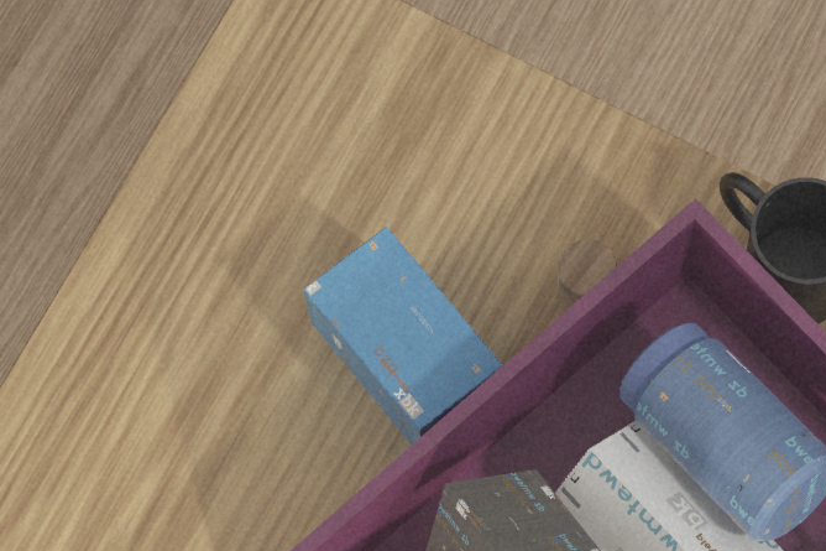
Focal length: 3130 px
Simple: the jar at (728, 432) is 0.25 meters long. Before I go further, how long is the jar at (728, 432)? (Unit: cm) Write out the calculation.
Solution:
Physical size = 25.0 cm, as given
There's nothing to calculate: the length is 25.0 cm.
